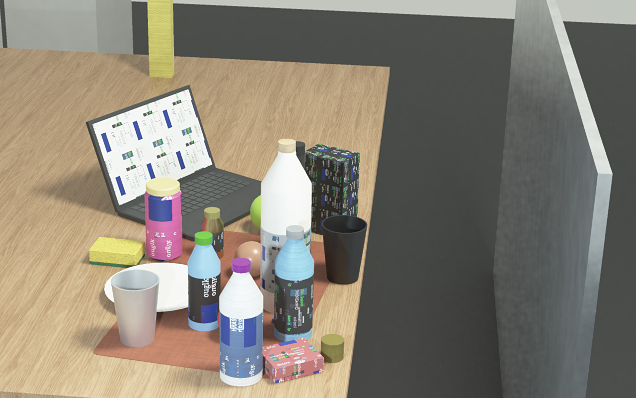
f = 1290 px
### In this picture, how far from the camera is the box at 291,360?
About 208 centimetres.

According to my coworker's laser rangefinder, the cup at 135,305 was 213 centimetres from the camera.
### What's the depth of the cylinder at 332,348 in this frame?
213 centimetres.

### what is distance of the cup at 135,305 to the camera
213 centimetres.

